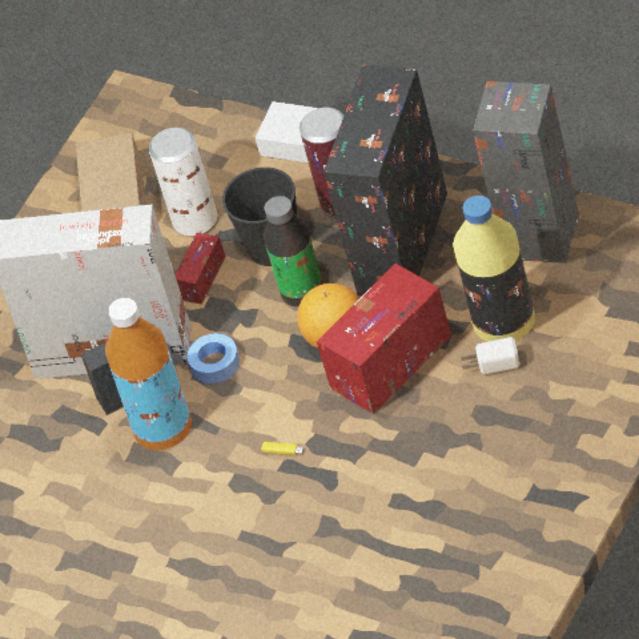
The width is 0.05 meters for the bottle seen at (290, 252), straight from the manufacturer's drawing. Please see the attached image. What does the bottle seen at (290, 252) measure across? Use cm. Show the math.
Real size = 5.0 cm (given)
There's nothing to calculate: the width is 5.0 cm.
